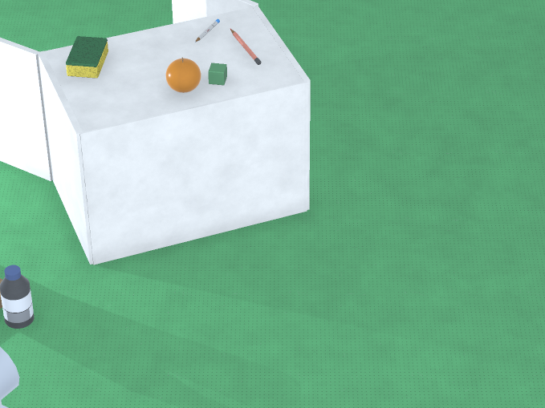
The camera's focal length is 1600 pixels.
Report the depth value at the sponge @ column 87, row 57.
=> 316 centimetres
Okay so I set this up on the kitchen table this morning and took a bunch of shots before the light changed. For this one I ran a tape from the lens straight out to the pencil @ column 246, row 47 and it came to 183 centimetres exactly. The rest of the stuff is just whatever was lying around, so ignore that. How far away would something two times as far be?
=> 366 centimetres
